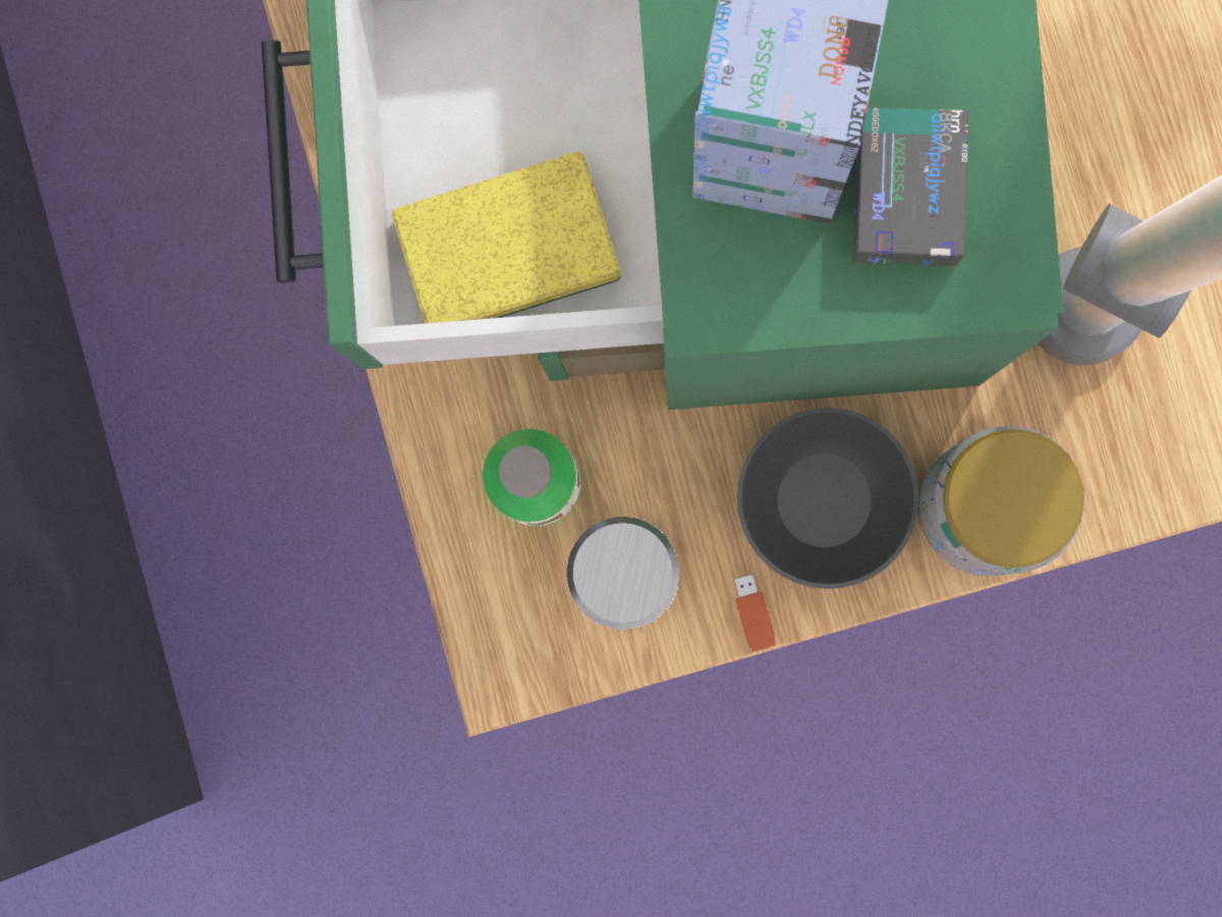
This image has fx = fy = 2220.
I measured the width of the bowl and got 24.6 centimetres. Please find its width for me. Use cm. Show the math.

Actual size ≈ 24.6 cm, as given
There's nothing to calculate: the width is 24.6 cm.
